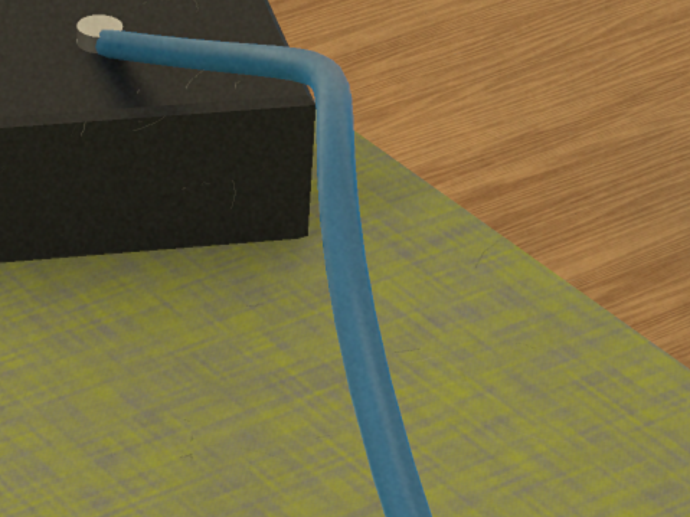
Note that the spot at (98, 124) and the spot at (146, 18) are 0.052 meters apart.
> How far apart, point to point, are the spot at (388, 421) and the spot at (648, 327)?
1.576 meters
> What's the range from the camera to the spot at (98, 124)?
0.87 meters
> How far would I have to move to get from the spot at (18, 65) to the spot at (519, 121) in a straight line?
1.476 meters
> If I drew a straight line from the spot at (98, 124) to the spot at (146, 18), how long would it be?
0.052 meters
